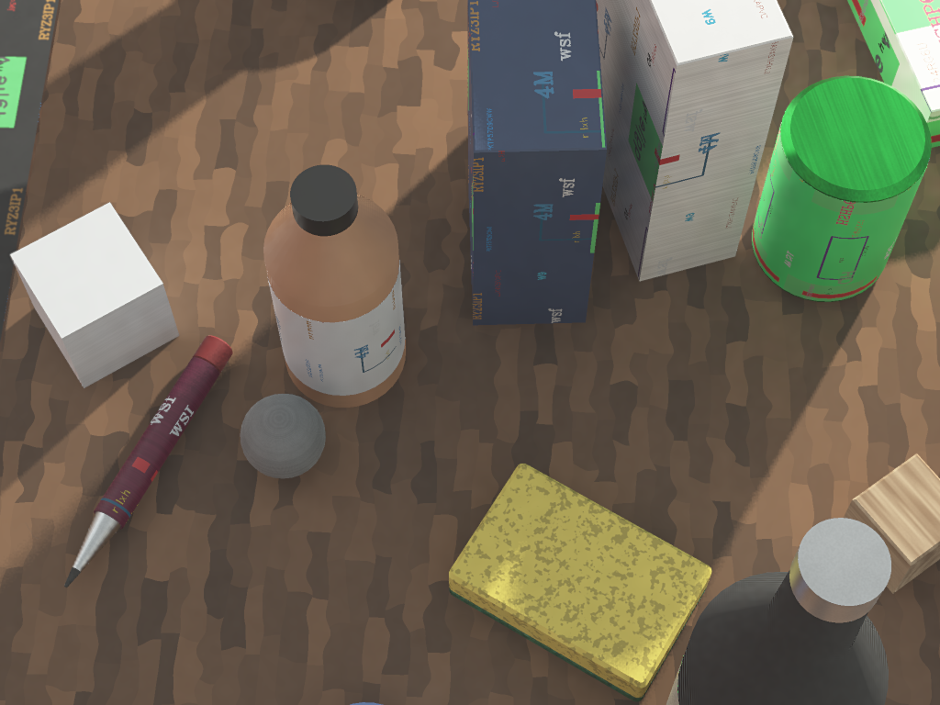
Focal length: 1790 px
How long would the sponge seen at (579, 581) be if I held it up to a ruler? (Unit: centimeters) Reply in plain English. close to 11 centimeters
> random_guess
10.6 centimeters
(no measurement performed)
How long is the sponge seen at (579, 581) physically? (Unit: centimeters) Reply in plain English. 11 centimeters or so.
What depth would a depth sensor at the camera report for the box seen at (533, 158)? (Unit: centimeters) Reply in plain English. Close to 80.9 centimeters.
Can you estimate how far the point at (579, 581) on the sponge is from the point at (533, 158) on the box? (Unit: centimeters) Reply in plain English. My estimate is 20.6 centimeters.
